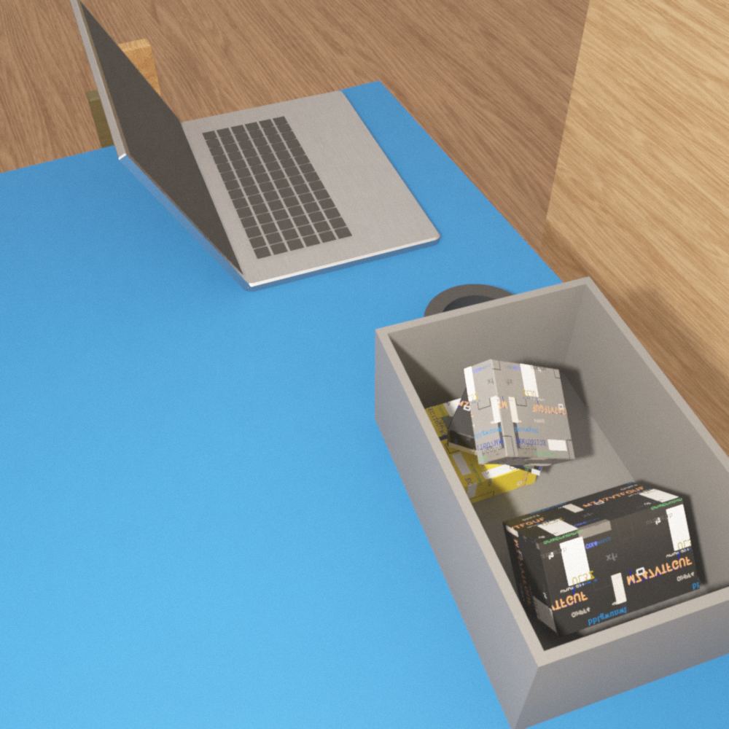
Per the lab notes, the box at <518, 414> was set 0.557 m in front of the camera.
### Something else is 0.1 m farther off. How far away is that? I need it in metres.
0.657 m

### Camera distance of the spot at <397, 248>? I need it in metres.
0.83 m

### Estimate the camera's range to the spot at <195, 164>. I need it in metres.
0.897 m

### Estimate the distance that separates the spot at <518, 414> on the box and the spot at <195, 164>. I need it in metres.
0.51 m

